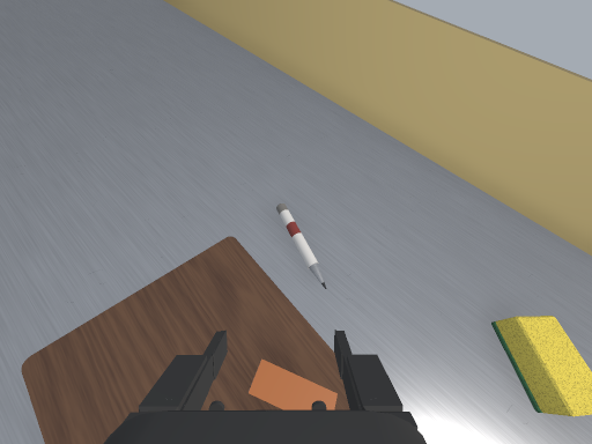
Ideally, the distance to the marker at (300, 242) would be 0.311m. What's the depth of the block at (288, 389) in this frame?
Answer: 0.209m.
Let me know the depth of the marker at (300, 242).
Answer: 0.319m.
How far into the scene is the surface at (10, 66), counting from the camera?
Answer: 0.457m.
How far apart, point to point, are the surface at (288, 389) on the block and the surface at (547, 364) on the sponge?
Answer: 0.299m.
